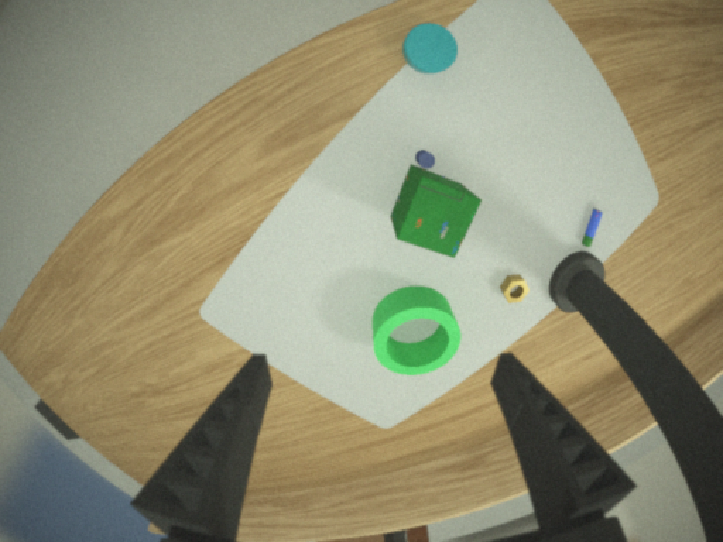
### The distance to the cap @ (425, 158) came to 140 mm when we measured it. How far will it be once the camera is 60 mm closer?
80 mm.

